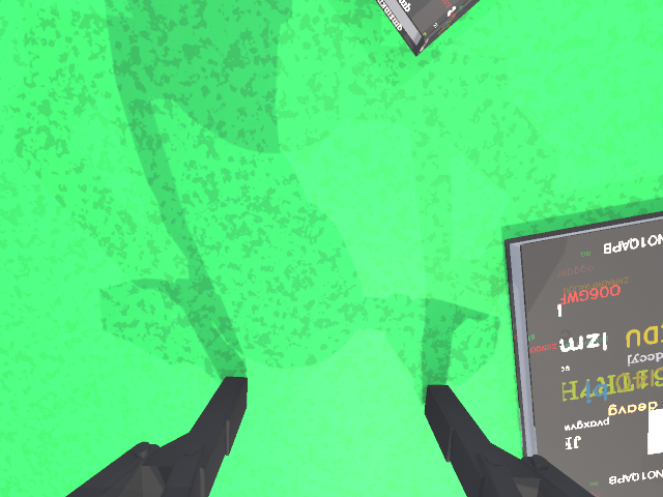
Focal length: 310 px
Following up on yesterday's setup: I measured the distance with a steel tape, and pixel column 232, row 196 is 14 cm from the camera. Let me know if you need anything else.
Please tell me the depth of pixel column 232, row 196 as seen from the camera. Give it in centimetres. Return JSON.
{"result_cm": 14}

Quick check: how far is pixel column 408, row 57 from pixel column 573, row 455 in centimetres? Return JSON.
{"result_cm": 19.5}

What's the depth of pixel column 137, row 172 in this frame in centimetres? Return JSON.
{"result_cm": 13.9}

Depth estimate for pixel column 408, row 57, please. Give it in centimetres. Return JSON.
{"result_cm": 12.8}

